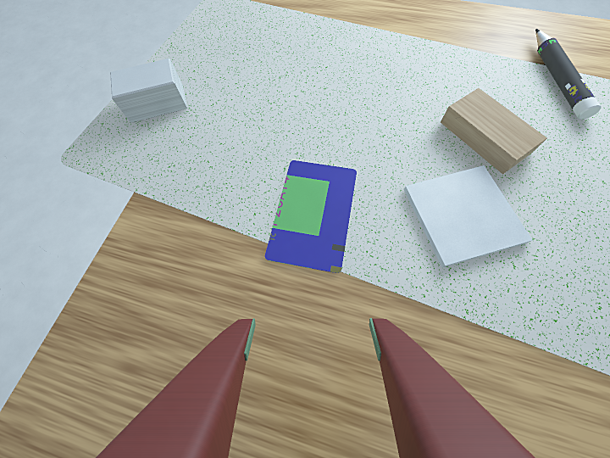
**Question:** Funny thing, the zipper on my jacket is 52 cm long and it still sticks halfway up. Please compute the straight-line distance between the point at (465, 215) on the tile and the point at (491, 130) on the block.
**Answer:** Around 7.3 cm.

